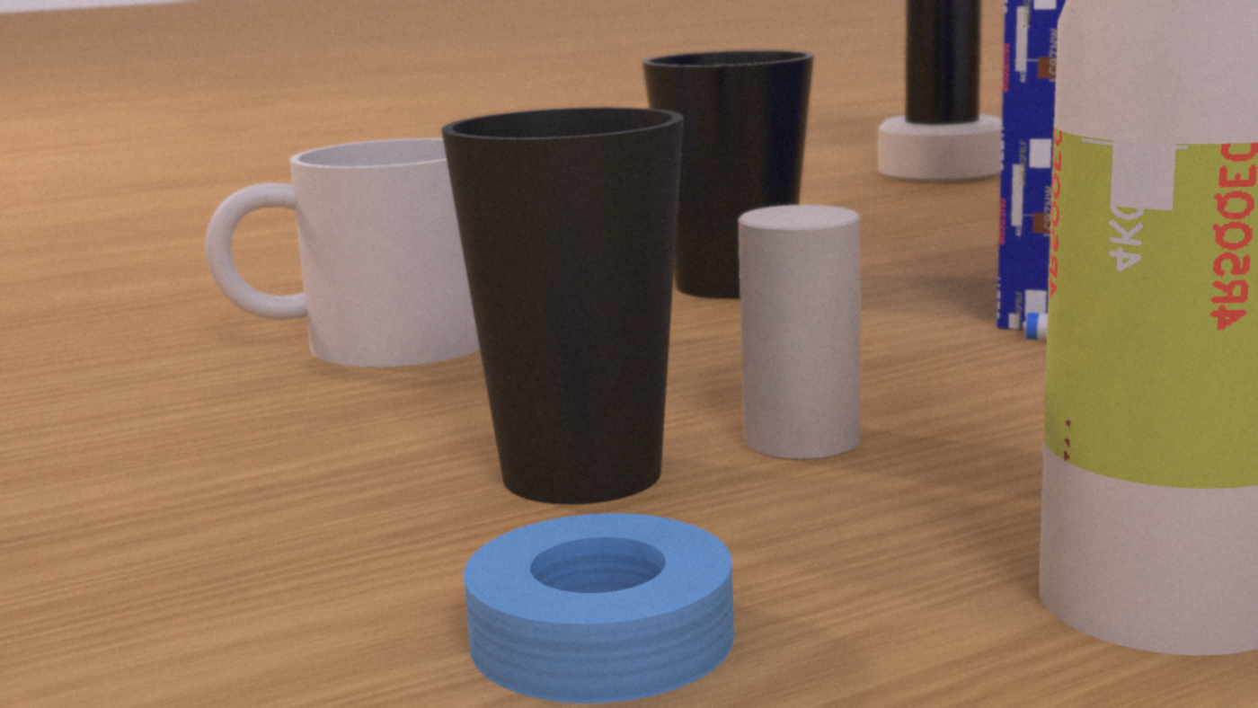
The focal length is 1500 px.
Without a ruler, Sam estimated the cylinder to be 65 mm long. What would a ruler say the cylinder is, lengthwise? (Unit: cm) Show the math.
Depth: about 47.0 cm
Edge pixels: (799, 205), (800, 459)
Size in the image = sqrt((800 - 799)^2 + (459 - 205)^2) = 254 px
Physical size = depth * size in the image / focal length = 47.0 * 254 / 1500 = 8.0 cm
